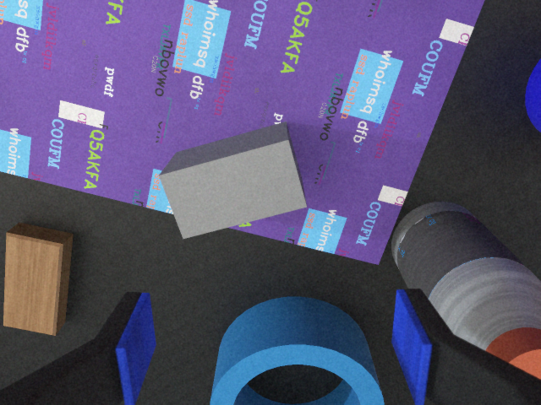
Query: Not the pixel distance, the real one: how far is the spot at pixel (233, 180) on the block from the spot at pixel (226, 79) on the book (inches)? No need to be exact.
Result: Around 2 inches
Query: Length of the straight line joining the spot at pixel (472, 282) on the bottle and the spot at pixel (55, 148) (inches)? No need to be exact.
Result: Around 9 inches
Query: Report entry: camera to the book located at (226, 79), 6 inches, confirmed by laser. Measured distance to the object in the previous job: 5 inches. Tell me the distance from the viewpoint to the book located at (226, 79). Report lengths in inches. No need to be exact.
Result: 6 inches
